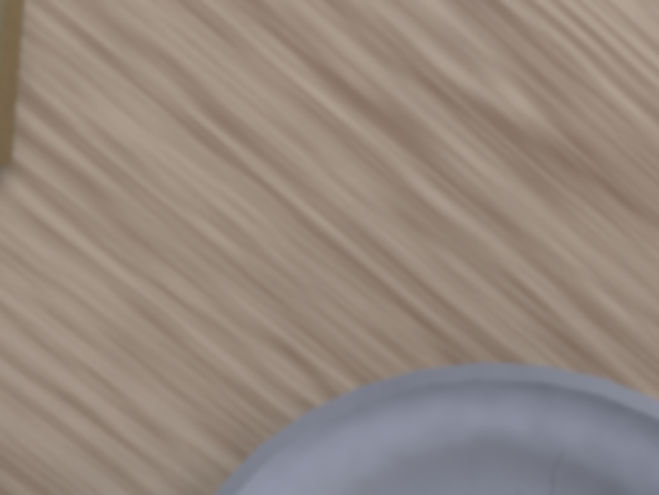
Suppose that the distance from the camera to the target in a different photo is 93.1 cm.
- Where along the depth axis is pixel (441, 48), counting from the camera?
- 18 cm
